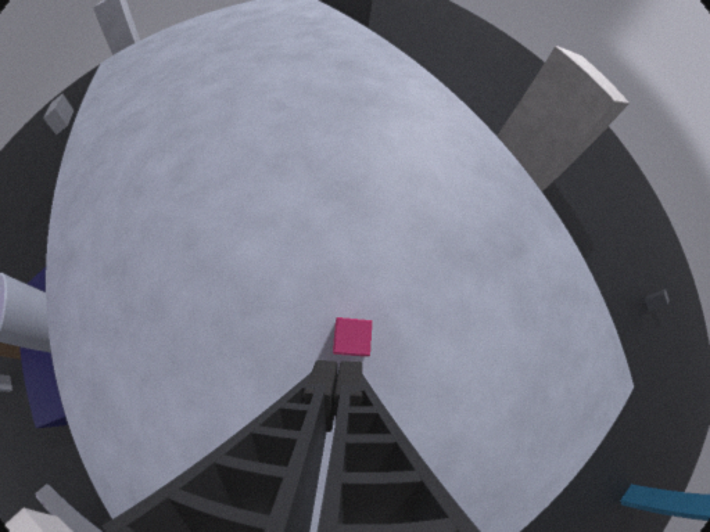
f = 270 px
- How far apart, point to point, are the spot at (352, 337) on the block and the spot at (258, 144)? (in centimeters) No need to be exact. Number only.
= 20
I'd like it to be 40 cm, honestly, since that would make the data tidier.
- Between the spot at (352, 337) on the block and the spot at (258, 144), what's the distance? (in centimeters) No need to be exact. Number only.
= 20
